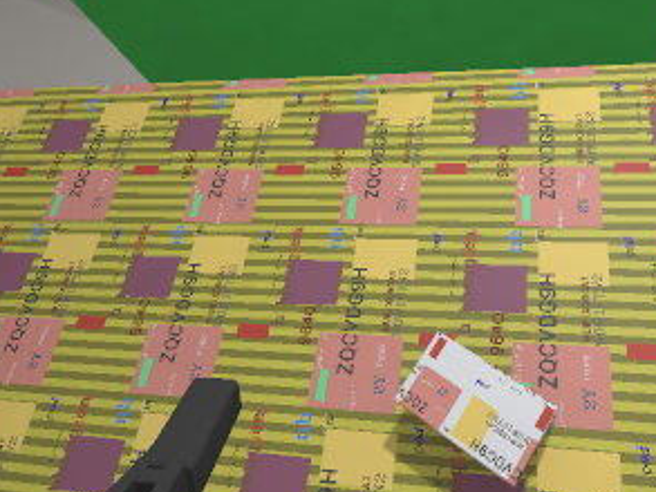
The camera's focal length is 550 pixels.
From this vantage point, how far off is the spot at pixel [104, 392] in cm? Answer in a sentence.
Measured from the camera, the spot at pixel [104, 392] is 49.1 cm away.
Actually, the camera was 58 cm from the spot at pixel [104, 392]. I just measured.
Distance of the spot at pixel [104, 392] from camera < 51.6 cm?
no
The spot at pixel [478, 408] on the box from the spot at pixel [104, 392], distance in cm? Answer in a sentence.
Measured in 3D, the distance from the spot at pixel [478, 408] on the box to the spot at pixel [104, 392] is 36.2 cm.
